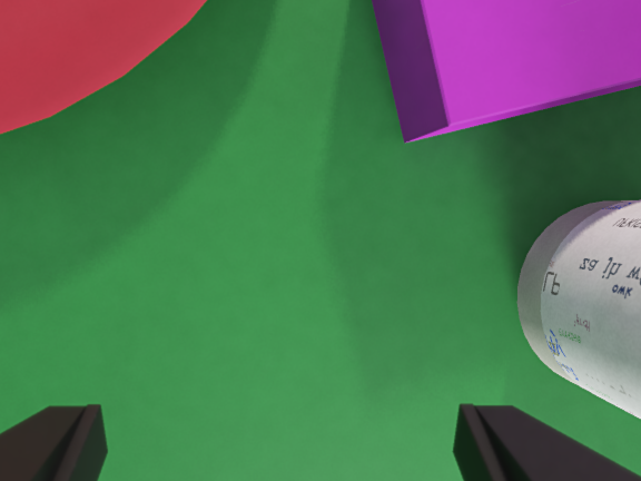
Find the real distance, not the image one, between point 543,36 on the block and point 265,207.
90 mm
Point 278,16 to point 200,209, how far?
65 mm
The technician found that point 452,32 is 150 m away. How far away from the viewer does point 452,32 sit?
It looks closer to 148 mm, so I'd double-check that 150 m.
